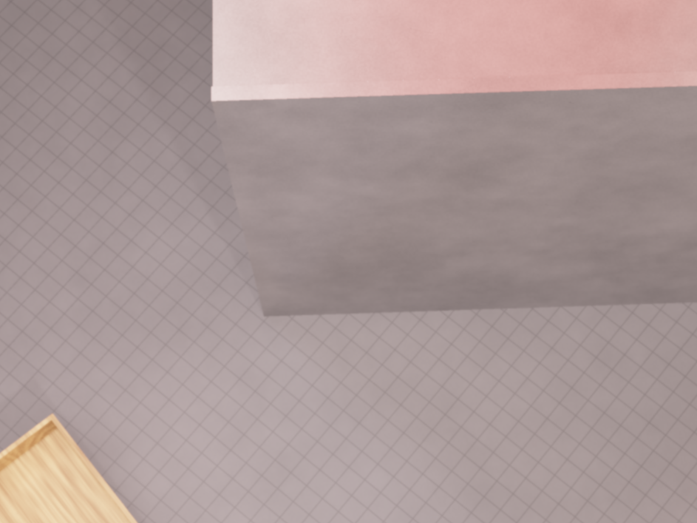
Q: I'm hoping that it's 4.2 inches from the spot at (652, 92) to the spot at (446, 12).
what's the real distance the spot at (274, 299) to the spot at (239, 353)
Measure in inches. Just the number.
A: 1.7
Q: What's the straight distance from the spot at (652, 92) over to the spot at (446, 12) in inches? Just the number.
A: 3.5
